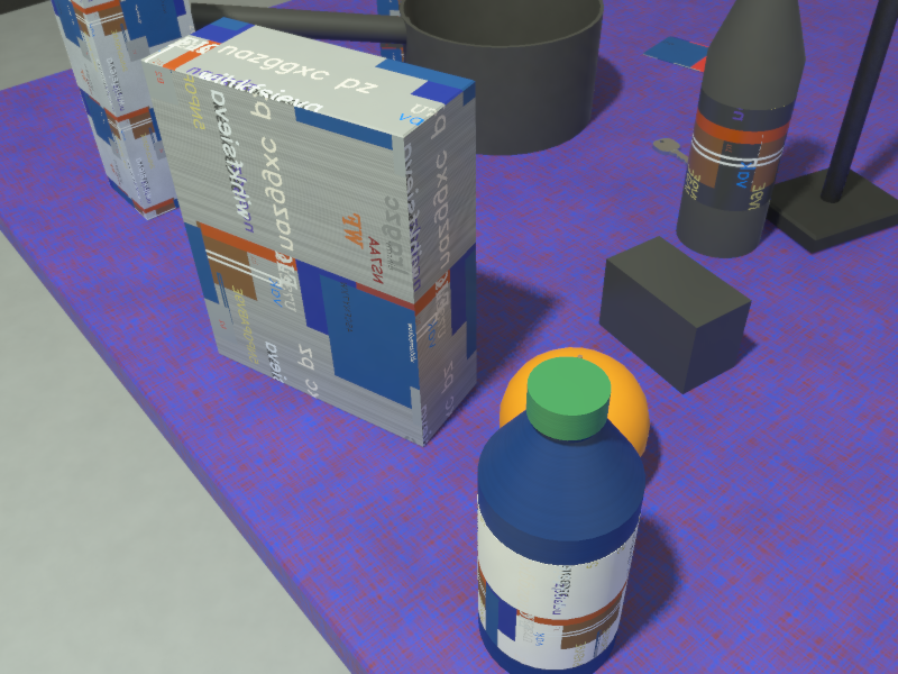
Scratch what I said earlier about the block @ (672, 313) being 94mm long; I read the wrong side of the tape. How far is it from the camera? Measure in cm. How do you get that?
Real size ≈ 9.6 cm
Opposite edges: (605, 268), (735, 360)
Apparent size = √((735 - 605)² + (360 - 268)²) = 159 px
Focal length ≈ 890 px
Depth = focal length × real size / apparent size = 890 × 9.6 / 159 = 53.7 cm
